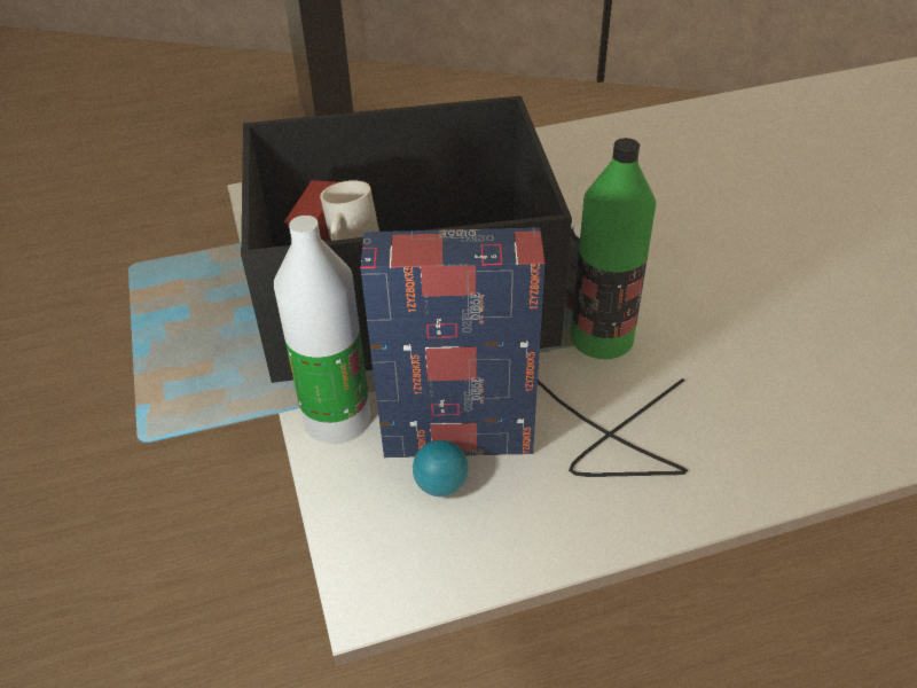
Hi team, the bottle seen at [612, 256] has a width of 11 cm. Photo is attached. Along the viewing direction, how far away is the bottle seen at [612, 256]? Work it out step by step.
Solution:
Actual size = 11.0 cm (as stated)
Edges: (580, 243), (647, 253)
Size in pixels = sqrt((647 - 580)**2 + (253 - 243)**2) = 68 px
Focal length ~ 910 px
Distance = focal length * actual size / size in pixels = 910 * 11.0 / 68 = 147.2 cm
